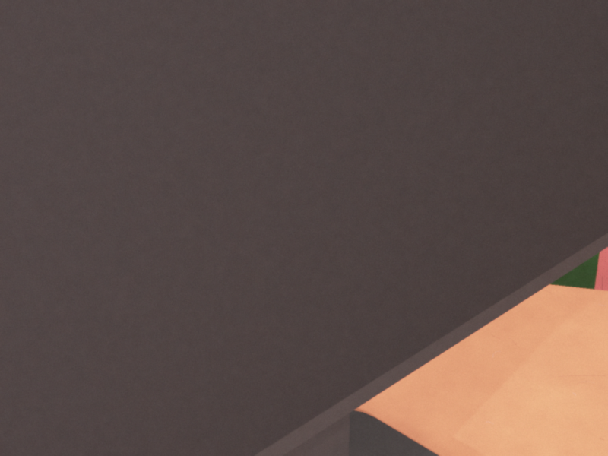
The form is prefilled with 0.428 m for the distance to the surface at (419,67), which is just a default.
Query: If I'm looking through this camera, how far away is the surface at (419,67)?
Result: ~0.54 m
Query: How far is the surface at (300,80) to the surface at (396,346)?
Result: ~0.171 m
